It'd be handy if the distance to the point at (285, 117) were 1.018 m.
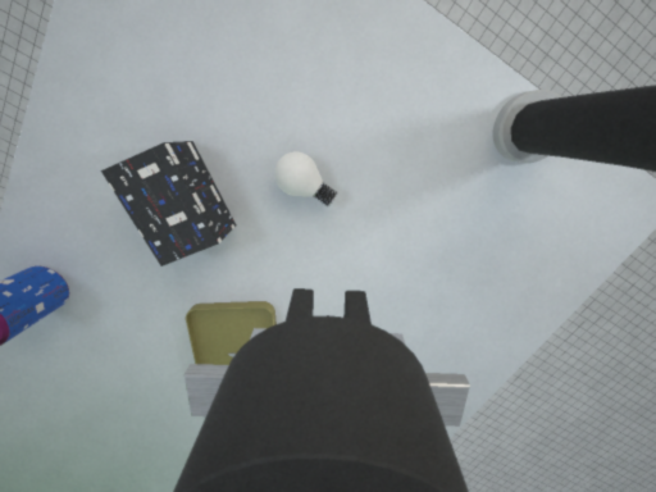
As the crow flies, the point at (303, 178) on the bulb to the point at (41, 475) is 0.822 m.
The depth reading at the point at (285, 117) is 0.418 m.
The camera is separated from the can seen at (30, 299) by 0.433 m.
